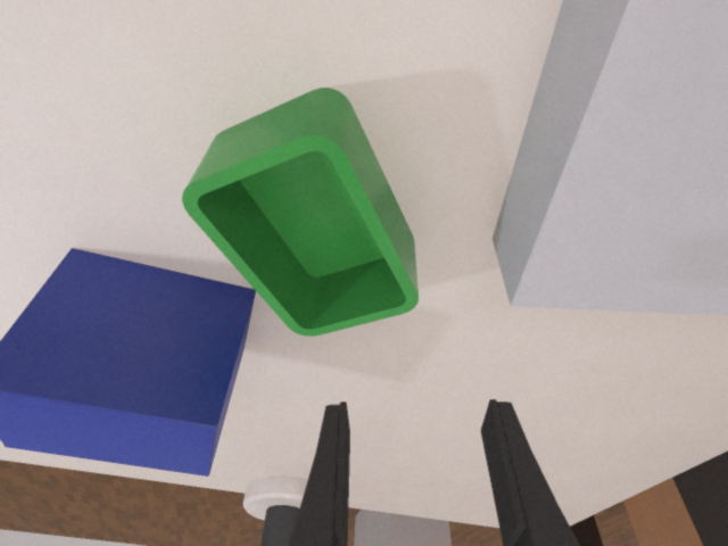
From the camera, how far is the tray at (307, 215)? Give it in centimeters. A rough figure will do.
21 cm
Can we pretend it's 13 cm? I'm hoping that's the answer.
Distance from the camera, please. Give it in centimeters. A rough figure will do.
21 cm
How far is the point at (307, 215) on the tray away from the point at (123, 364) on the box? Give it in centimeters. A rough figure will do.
11 cm
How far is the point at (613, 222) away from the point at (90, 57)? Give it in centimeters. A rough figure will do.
20 cm
